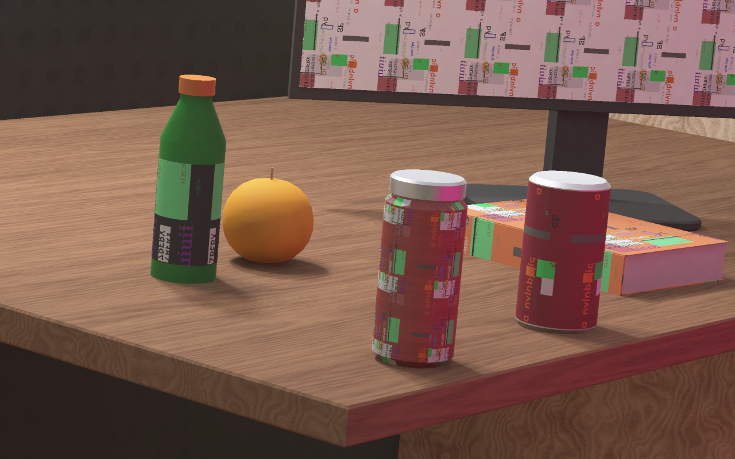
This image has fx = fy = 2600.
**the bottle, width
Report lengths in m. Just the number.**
0.05

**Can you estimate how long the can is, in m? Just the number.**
0.13

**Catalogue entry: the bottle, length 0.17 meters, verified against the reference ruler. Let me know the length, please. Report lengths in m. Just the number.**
0.17

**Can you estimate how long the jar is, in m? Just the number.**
0.15

